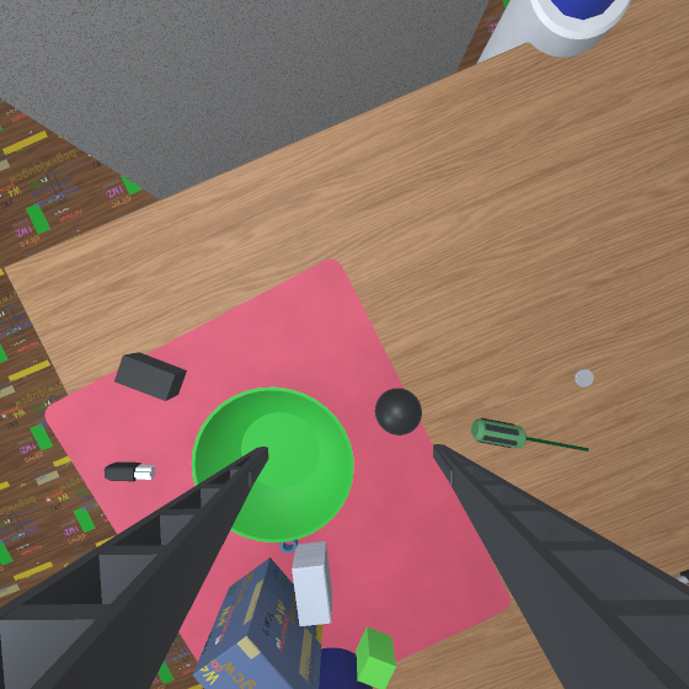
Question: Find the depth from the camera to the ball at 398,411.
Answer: Around 26.5 cm.

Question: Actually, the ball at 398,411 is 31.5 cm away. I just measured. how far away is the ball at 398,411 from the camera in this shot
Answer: The camera is 31.5 cm from the ball at 398,411.

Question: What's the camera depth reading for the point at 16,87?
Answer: 45.3 cm from the camera.

